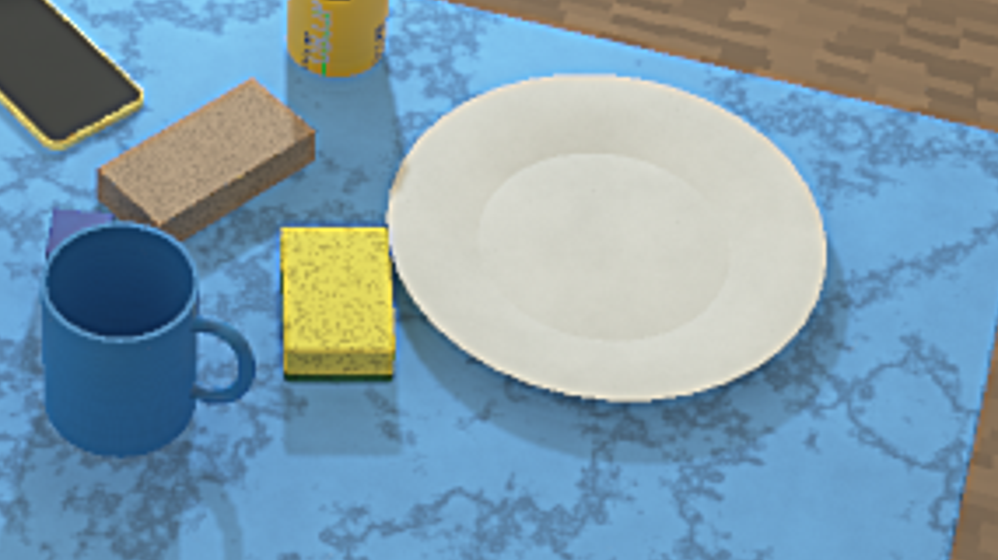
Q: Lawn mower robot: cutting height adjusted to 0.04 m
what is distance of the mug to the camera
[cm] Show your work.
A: Real span ≈ 10.6 cm
Opposite edges: (42, 388), (199, 289)
Apparent span = sqrt((199 - 42)^2 + (388 - 289)^2) = 186 px
Focal length ≈ 3250 px
Distance = focal length * real span / apparent span = 3250 * 10.6 / 186 = 185.2 cm
